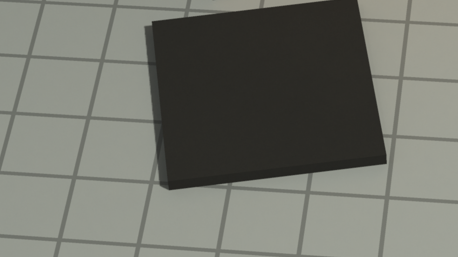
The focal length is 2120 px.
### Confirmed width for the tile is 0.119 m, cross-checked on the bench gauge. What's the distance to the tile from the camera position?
The tile has a depth from the camera of 1.184 m.

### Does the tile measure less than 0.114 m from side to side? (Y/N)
N.

